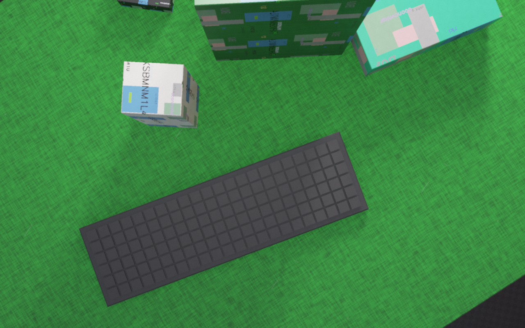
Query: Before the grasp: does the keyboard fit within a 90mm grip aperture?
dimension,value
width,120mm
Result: no
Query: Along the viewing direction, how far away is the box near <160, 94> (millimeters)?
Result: 717mm
